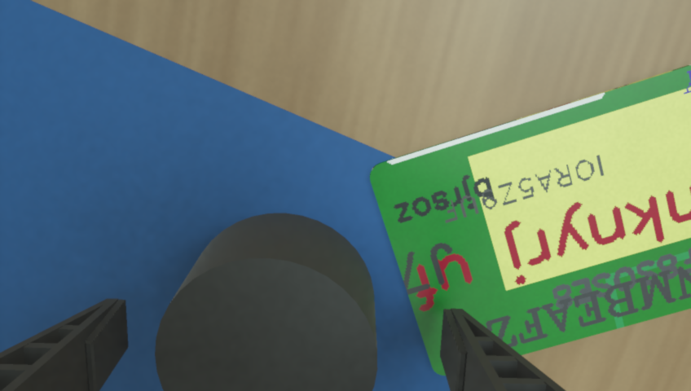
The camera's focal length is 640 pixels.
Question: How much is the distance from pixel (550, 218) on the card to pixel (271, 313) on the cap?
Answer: 0.064 meters

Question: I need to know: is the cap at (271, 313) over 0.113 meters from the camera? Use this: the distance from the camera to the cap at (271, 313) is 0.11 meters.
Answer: No

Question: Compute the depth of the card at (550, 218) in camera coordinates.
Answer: 0.129 meters

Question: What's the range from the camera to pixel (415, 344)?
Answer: 0.139 meters

